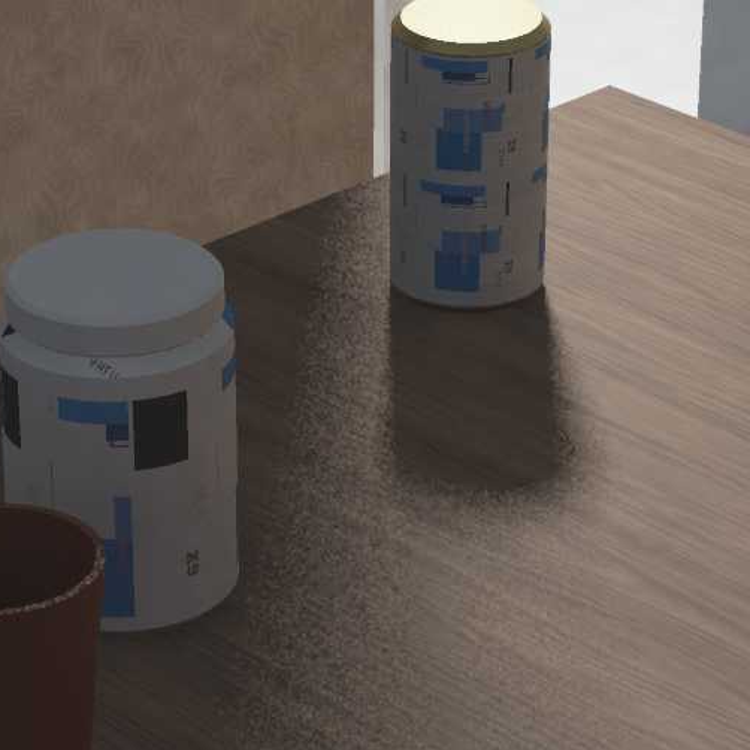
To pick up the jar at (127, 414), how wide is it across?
82mm
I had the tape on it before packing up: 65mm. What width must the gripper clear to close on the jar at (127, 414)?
65mm
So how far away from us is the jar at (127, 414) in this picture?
944mm
